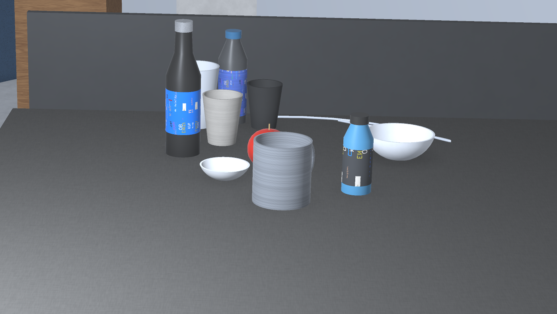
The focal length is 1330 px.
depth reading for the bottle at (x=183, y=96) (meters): 2.24
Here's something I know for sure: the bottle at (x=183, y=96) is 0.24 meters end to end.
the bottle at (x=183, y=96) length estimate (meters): 0.24
